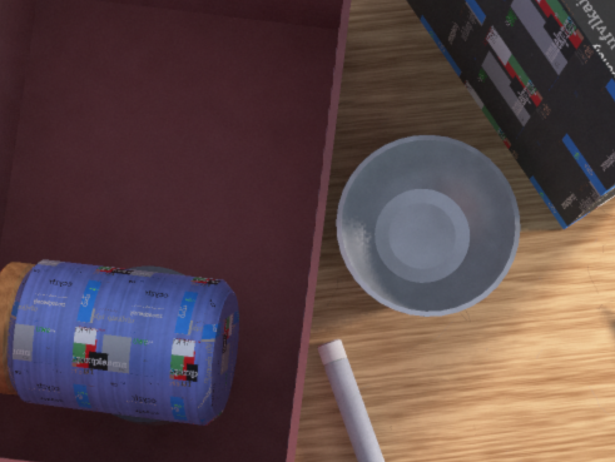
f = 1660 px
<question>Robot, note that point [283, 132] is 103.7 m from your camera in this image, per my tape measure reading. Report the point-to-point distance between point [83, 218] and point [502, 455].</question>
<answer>29.7 cm</answer>
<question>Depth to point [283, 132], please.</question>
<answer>It looks closer to 103.7 cm, so I'd double-check that 103.7 m.</answer>
